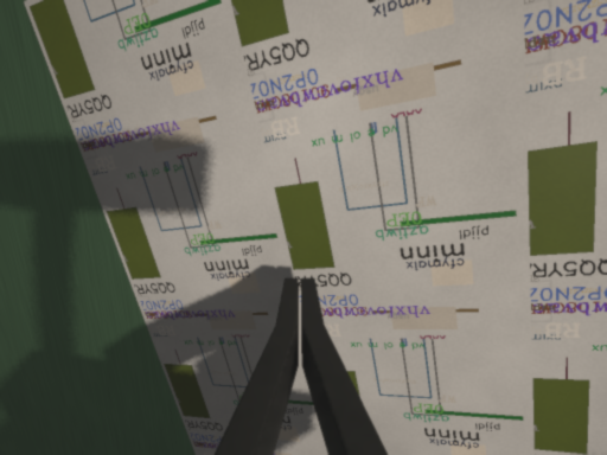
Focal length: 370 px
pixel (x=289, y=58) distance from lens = 109 mm.
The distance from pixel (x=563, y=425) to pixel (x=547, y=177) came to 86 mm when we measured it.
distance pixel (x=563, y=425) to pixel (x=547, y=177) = 86 mm.
